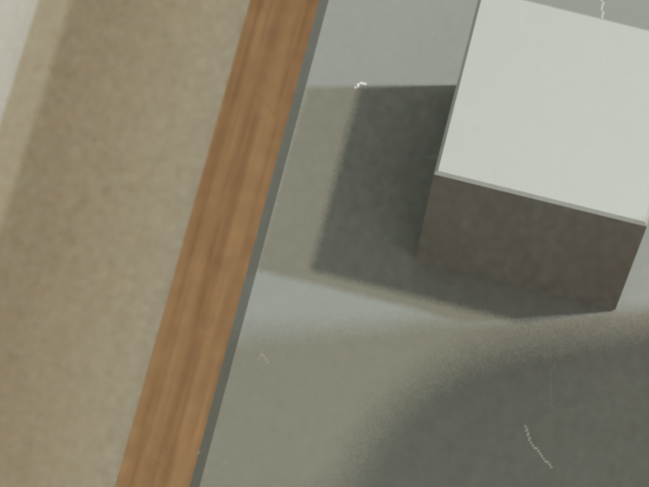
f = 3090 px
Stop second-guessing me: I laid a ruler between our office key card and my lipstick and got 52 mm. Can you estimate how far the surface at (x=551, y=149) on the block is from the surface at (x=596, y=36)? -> 26 mm
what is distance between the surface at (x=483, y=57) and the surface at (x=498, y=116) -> 12 mm
